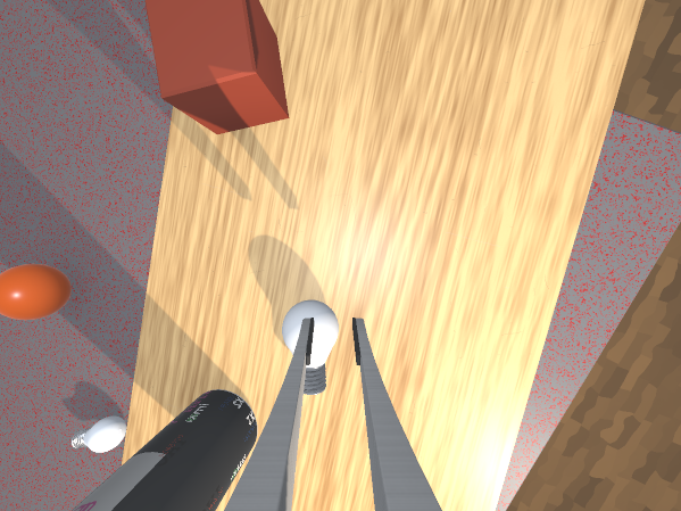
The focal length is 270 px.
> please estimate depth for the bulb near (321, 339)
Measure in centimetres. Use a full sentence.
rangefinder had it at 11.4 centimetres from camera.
The bulb near (321, 339) sits 11.4 centimetres from the camera.
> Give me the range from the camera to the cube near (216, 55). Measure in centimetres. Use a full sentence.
The depth of the cube near (216, 55) is 9.7 centimetres.
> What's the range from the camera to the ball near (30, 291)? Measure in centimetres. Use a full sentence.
The distance between the lens and the ball near (30, 291) is 13.2 centimetres.
